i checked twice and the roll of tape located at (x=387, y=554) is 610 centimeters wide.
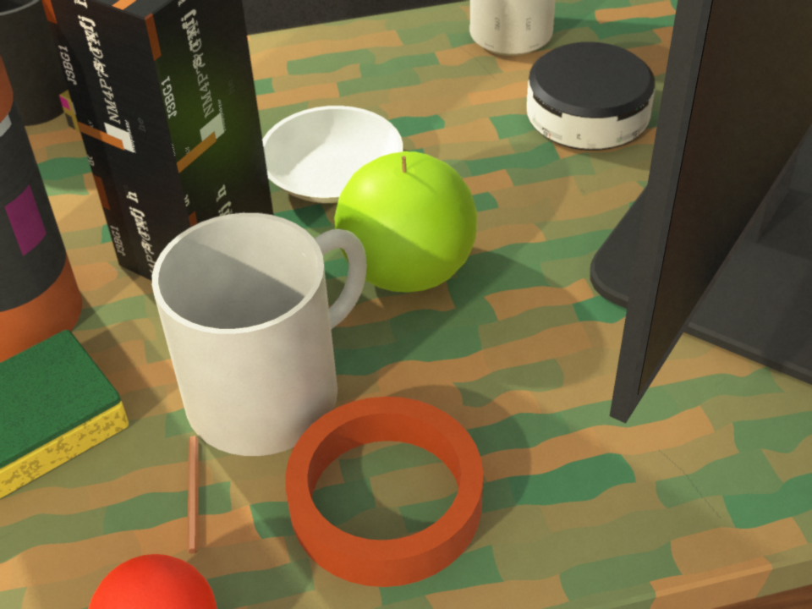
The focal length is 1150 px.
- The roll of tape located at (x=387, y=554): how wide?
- It looks closer to 9.5 centimeters, so I'd double-check that 610 centimeters.
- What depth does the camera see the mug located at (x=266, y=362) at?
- About 55.4 centimeters
